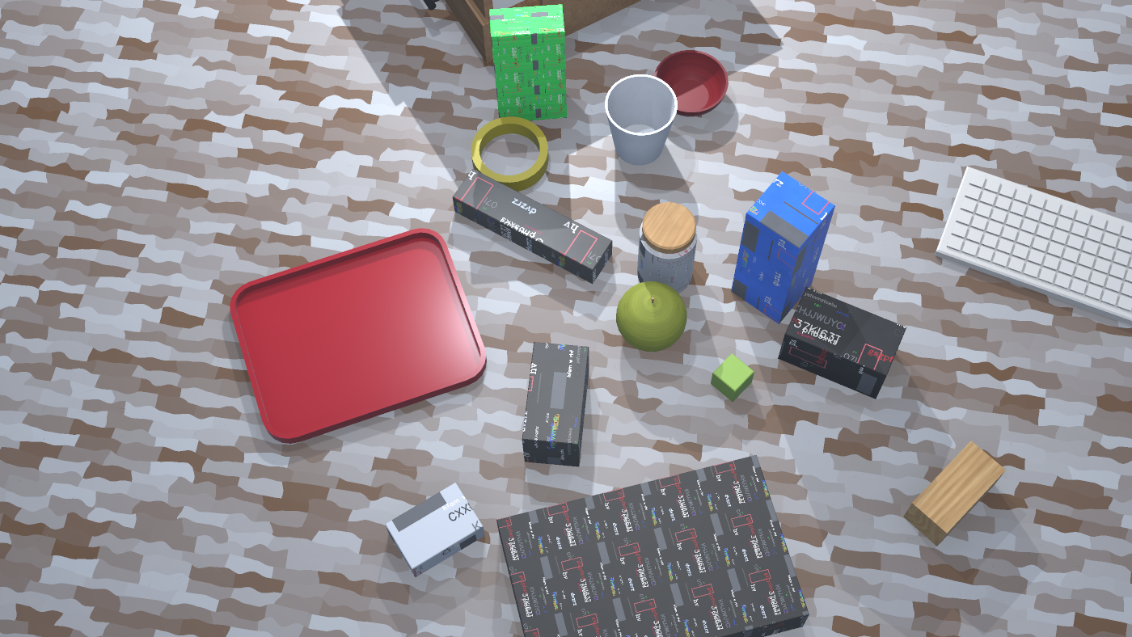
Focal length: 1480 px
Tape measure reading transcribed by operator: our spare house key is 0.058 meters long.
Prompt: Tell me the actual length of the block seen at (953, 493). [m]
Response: 0.11 meters

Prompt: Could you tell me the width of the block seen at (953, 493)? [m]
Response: 0.05 meters

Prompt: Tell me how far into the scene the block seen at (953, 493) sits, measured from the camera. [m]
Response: 1.62 meters

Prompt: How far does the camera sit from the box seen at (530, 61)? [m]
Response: 1.77 meters

